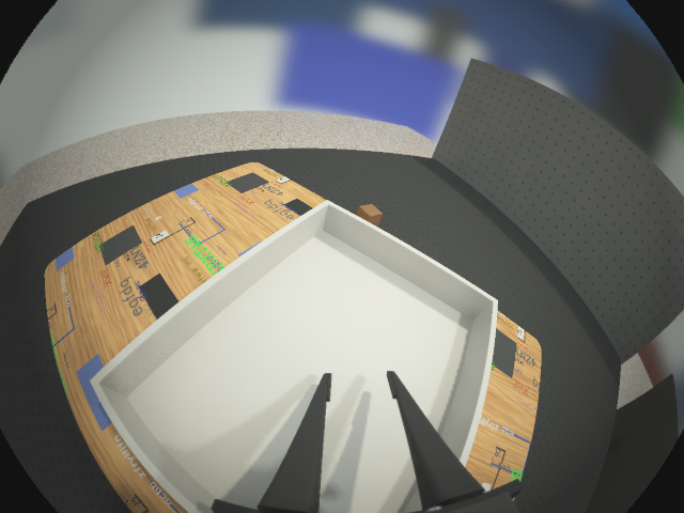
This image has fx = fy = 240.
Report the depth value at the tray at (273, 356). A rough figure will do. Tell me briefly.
It's 0.16 m away.

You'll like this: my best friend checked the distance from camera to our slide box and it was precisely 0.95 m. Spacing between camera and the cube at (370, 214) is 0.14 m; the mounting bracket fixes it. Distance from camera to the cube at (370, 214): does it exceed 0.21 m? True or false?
False

